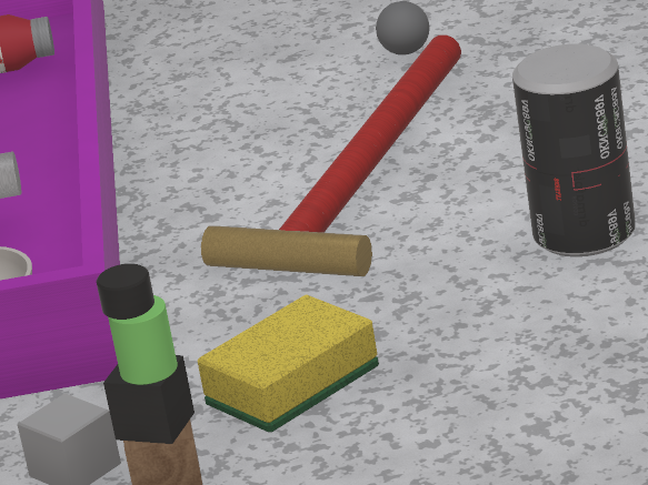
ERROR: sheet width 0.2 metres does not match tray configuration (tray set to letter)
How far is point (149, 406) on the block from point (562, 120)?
Looks like 0.34 metres.
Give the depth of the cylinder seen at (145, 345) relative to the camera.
Looks like 1.58 metres.
